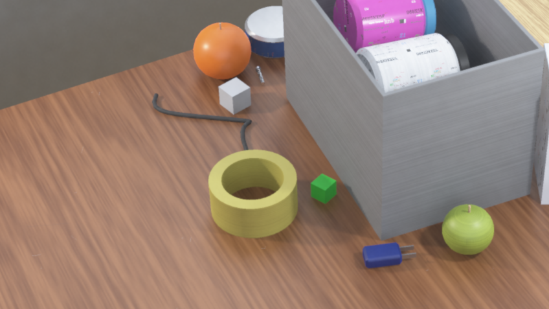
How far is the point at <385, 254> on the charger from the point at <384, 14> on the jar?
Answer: about 0.29 m
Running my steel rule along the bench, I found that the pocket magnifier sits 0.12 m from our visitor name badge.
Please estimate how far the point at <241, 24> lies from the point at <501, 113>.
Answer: about 0.8 m
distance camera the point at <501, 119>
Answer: about 1.63 m
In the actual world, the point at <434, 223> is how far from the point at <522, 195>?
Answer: about 0.12 m
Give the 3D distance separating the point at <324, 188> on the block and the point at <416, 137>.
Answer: about 0.17 m
